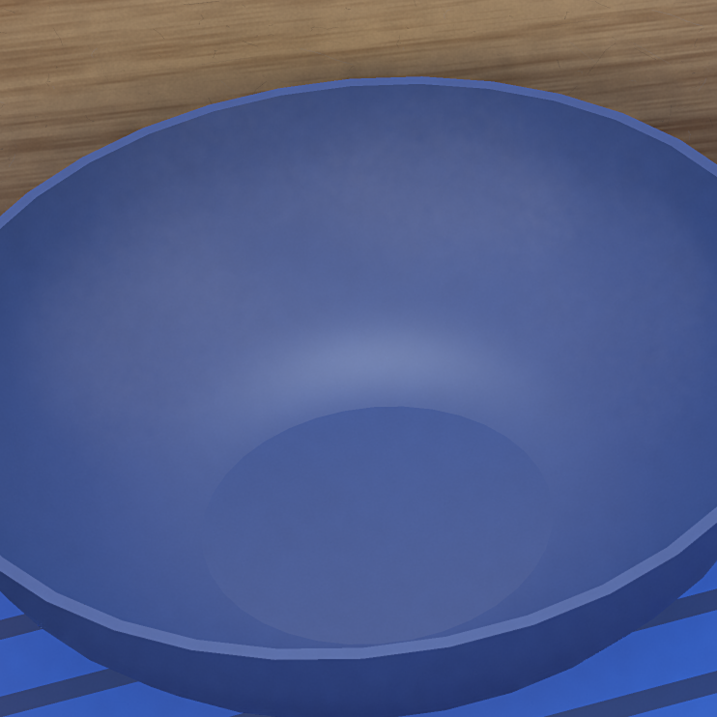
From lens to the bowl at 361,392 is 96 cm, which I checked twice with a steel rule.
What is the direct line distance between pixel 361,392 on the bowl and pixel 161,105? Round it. It comes to 10 cm.
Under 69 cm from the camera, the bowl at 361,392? No.
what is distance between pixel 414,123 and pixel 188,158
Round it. Straight line: 6 cm.
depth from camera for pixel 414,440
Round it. 94 cm from the camera.
